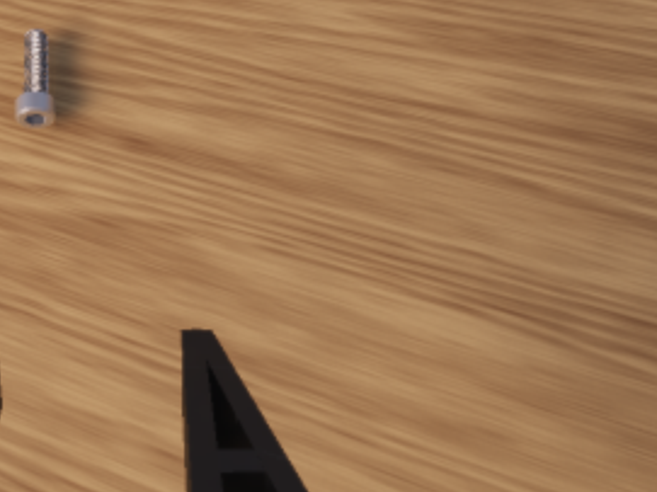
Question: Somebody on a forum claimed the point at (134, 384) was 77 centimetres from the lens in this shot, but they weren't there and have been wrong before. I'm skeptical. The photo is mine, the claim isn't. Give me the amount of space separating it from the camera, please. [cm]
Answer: 18

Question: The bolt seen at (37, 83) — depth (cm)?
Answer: 19

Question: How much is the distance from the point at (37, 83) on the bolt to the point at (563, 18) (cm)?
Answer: 16

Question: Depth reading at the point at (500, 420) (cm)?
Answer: 18

